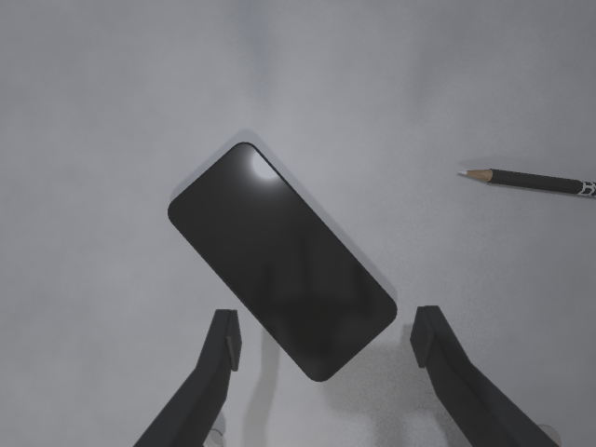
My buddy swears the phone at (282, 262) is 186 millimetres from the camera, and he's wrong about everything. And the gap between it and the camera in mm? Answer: 230 millimetres.
